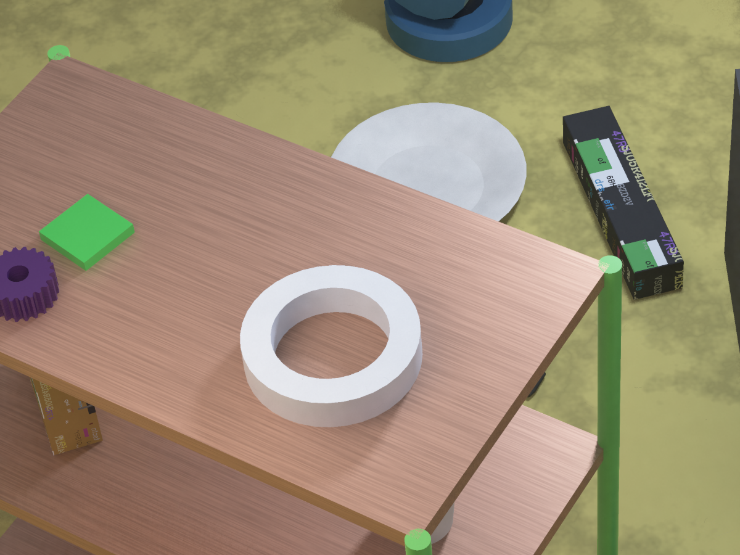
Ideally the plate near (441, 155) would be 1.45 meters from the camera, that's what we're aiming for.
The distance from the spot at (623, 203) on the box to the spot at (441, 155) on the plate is 0.19 meters.
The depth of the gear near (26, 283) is 1.58 meters.
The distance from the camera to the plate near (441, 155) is 2.2 meters.
